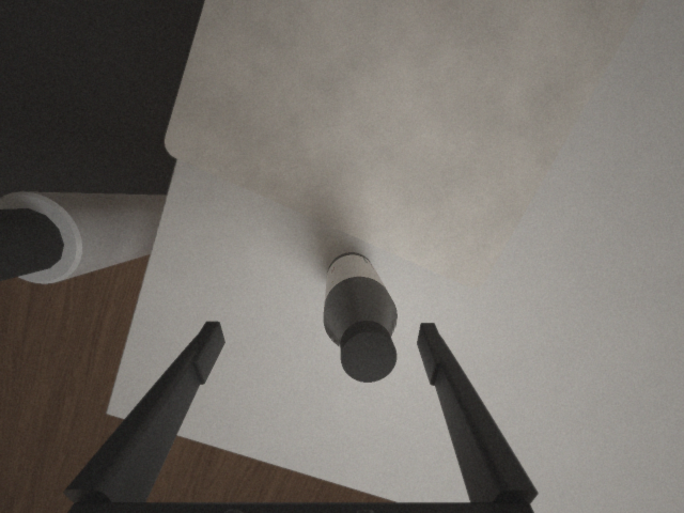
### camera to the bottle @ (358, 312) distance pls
Roughly 6.3 inches.

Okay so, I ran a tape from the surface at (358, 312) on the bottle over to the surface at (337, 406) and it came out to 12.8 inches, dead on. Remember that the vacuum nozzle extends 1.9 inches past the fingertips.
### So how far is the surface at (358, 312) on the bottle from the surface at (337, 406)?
12.8 inches.

